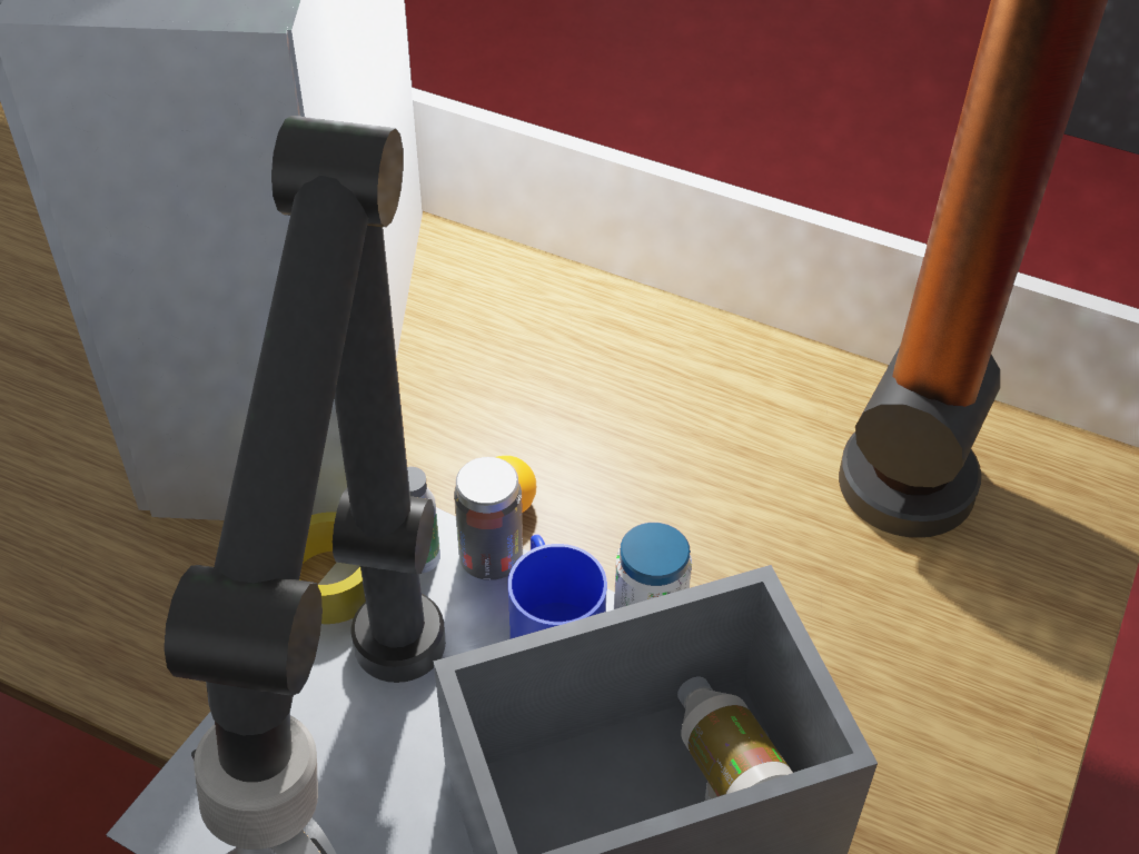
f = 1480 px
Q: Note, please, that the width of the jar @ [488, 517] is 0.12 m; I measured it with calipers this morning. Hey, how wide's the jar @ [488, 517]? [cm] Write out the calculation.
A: Actual size ≈ 12.0 cm, as given
No estimate is needed, so the answer is 12.0 cm.
